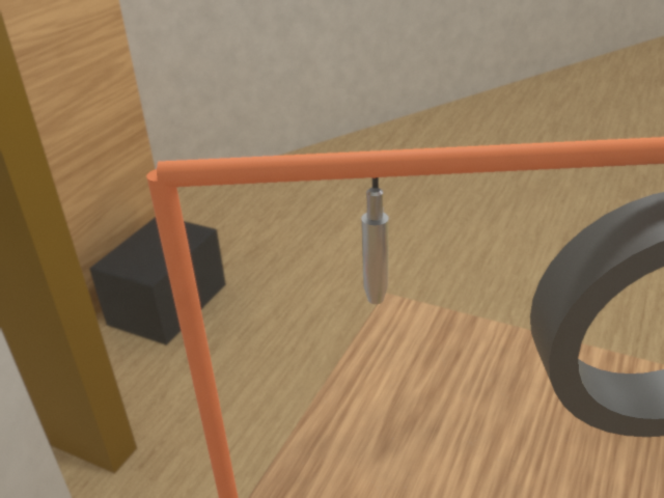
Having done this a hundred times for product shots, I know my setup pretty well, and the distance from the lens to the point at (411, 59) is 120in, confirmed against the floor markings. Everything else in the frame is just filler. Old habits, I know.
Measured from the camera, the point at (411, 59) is 120in away.
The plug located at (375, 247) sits 8.7in from the camera.
